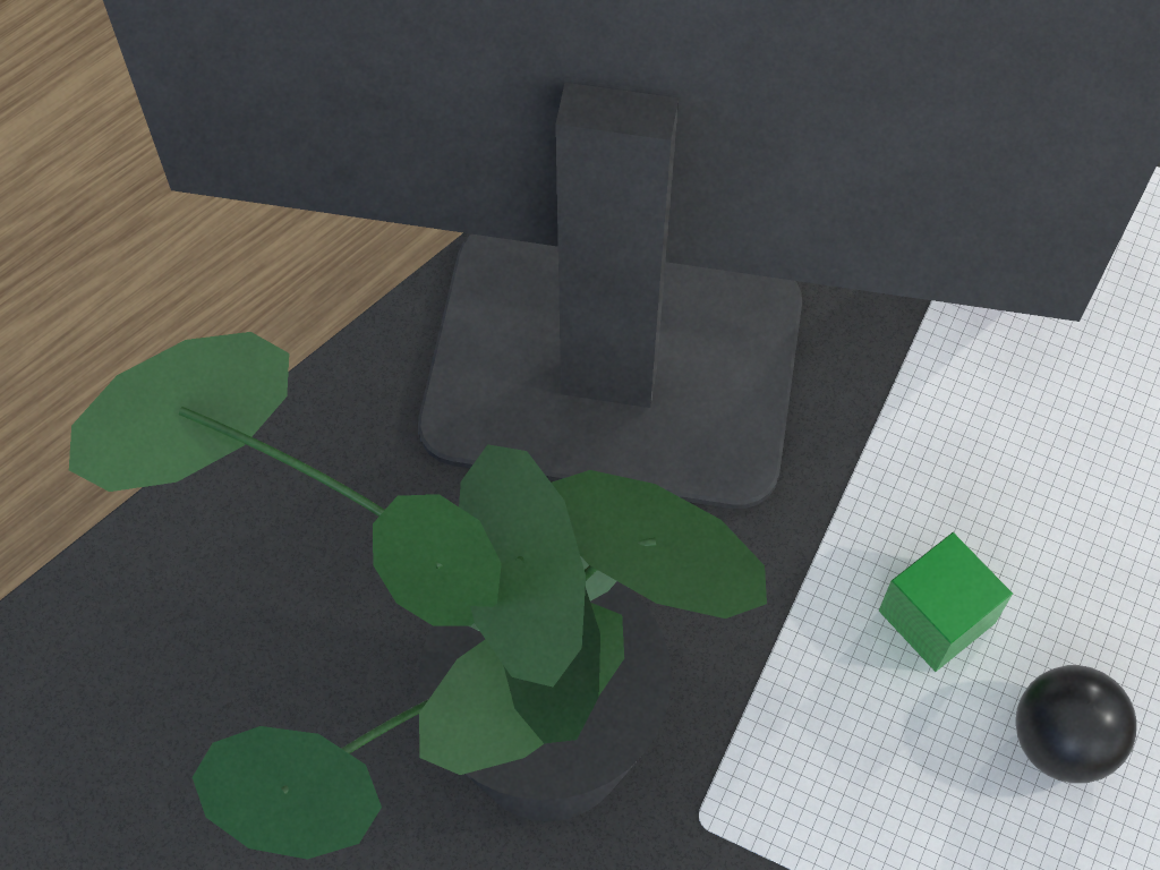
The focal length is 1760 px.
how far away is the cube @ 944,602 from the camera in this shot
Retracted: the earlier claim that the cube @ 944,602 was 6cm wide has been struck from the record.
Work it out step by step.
Real size ≈ 6.3 cm
Edge pixels: (904, 638), (983, 564)
Size in the image = √((983 − 904)² + (638 − 564)²) = 108 px
Depth = focal length × real size / size in the image = 1760 × 6.3 / 108 = 102.7 cm
